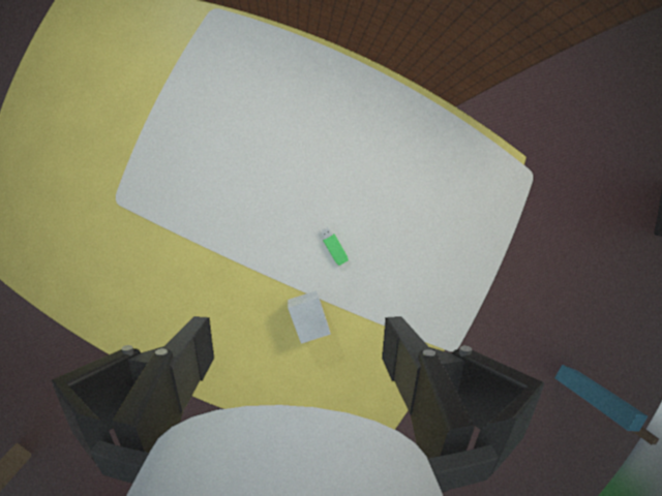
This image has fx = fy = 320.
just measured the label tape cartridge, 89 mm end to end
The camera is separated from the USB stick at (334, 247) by 414 mm.
